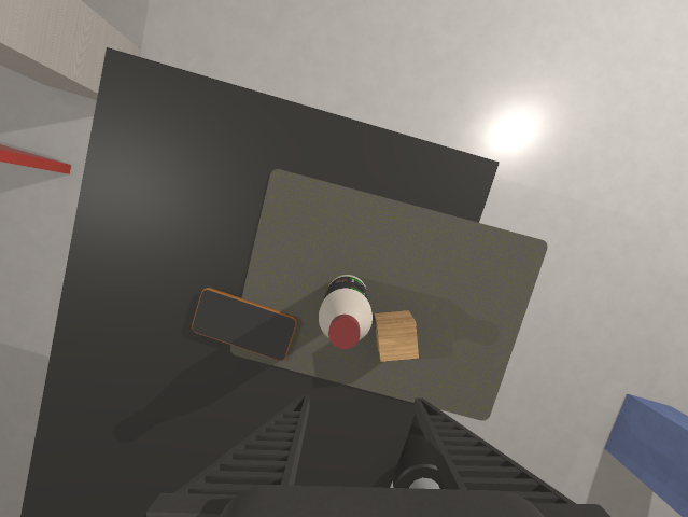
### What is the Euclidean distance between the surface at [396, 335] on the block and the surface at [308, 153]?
27.8 centimetres.

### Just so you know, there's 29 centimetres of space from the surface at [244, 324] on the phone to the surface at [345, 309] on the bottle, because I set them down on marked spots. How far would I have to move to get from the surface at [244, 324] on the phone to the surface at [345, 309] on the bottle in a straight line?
29 centimetres.

